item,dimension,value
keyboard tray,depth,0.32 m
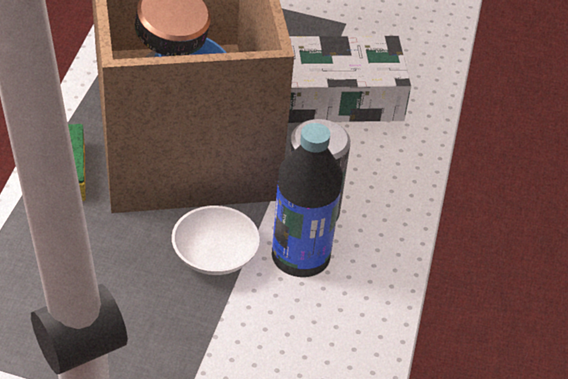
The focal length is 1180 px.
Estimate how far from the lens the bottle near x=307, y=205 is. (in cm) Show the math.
Physical size ≈ 6.6 cm
Edges: (276, 196), (338, 203)
Size in the image = √((338 - 276)² + (203 - 196)²) = 62 px
Depth = focal length · physical size / size in the image = 1180 · 6.6 / 62 = 125.6 cm
